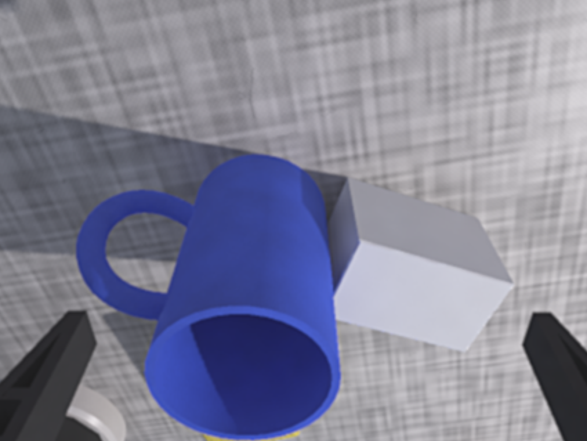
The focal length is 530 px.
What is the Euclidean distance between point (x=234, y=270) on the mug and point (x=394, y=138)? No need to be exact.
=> 0.11 m
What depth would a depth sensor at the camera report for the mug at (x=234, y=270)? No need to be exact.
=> 0.17 m
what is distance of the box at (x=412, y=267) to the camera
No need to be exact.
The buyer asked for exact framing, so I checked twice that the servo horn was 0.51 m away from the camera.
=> 0.22 m
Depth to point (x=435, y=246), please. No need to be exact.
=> 0.23 m
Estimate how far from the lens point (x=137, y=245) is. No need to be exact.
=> 0.28 m
